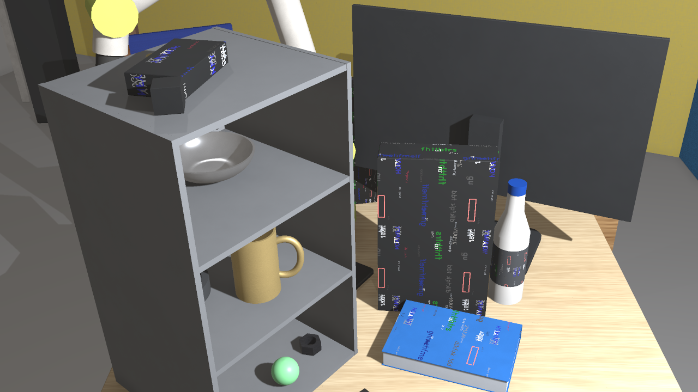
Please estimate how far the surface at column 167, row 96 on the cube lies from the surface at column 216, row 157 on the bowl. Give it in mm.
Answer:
Roughly 269 millimeters.
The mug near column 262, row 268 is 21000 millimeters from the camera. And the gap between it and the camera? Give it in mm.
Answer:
21000 millimeters can't be right. It looks like about 970 millimeters.
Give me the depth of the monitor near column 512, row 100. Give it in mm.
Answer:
Roughly 1231 millimeters.
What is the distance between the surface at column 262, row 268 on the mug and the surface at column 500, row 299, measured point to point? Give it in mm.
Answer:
It comes to 480 millimeters.
